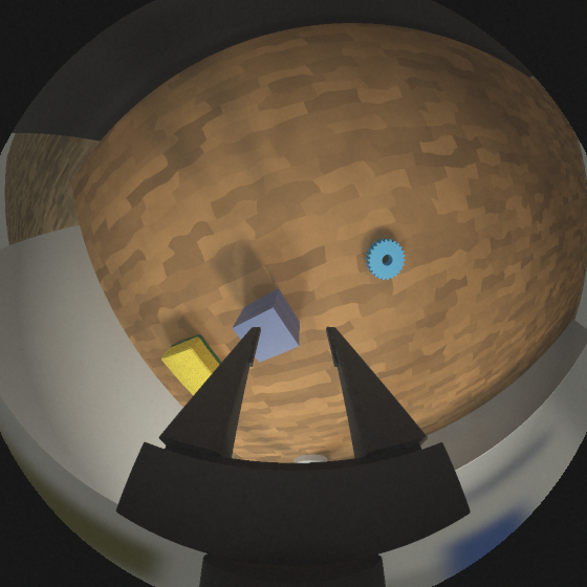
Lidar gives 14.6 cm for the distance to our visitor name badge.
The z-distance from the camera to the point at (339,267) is 21.9 cm.
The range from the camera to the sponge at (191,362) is 23.8 cm.
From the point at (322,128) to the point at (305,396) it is 36.9 cm.
